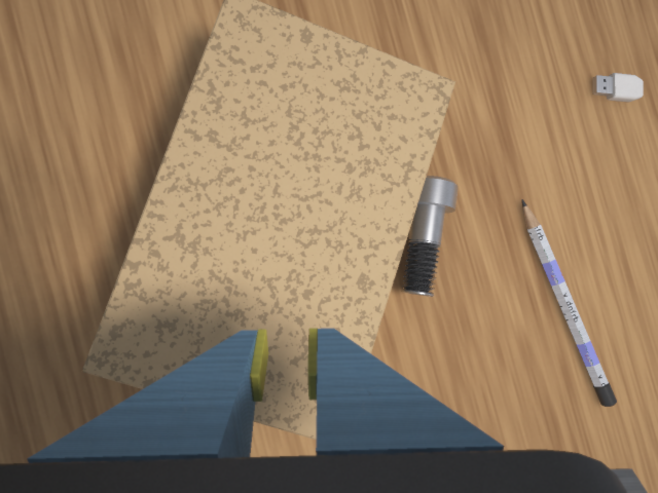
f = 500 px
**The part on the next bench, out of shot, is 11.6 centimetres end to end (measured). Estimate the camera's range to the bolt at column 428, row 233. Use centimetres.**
28.8 centimetres

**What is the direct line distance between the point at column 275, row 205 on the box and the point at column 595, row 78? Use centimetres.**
25.4 centimetres

